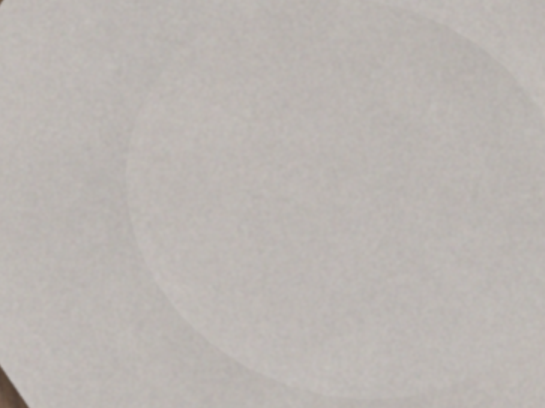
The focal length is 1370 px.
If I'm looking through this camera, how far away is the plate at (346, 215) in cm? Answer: Approx. 46.2 centimetres.
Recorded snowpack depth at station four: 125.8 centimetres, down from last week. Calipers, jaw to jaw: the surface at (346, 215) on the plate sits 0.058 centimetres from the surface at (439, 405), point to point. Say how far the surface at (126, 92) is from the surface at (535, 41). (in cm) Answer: Approx. 15.2 centimetres.
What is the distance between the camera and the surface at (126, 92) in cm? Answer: Approx. 47.1 centimetres.
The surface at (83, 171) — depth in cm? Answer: Approx. 45.2 centimetres.
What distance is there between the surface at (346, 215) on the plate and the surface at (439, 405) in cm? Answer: About 7.2 centimetres, going by the photo. Is 0.058 centimetres a typo?
